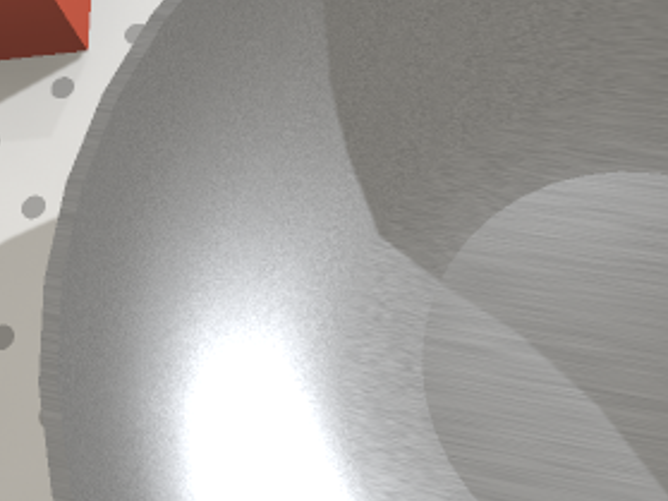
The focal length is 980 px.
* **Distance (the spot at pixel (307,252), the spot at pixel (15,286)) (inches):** 2.7
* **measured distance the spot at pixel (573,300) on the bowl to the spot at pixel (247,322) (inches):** 2.6
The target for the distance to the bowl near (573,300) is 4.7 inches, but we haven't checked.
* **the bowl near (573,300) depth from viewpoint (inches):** 7.8
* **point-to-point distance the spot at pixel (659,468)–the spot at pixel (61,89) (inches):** 6.2
